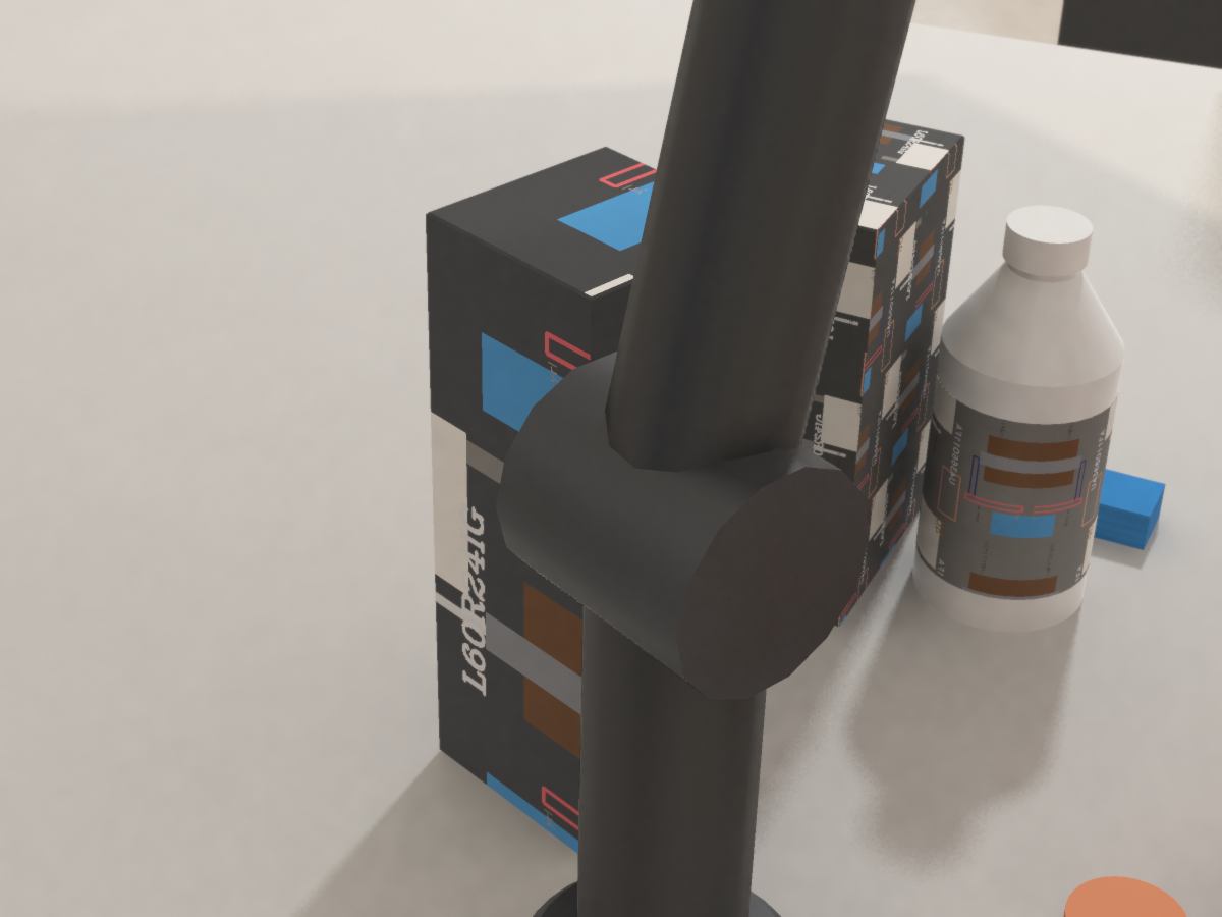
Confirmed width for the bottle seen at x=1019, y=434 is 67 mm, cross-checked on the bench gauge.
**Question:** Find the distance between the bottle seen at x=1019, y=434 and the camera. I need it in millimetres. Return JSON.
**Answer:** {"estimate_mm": 789}

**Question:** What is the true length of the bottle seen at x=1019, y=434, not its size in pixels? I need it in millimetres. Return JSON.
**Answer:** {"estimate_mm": 166}

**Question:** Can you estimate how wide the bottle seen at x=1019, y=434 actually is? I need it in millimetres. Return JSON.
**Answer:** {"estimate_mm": 67}

